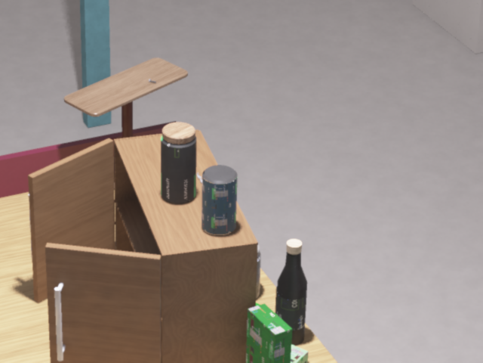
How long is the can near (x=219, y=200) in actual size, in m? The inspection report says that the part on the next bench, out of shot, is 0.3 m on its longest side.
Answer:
0.13 m
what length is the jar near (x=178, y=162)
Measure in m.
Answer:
0.16 m
